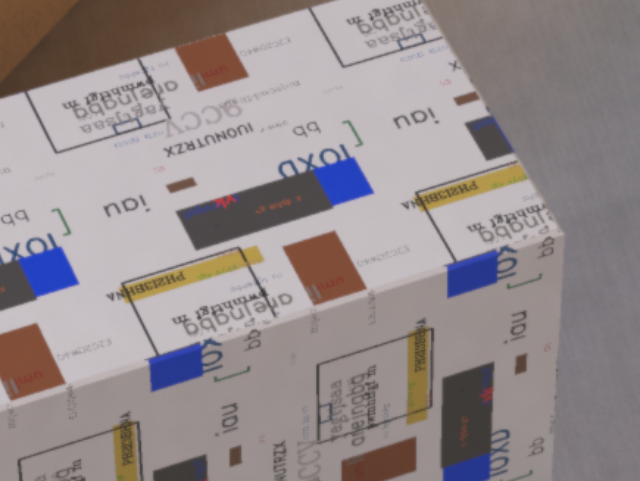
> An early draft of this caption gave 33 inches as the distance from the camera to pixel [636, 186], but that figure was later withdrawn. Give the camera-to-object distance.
32.5 inches
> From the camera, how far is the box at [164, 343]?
27.3 inches
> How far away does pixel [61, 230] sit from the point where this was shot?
28 inches
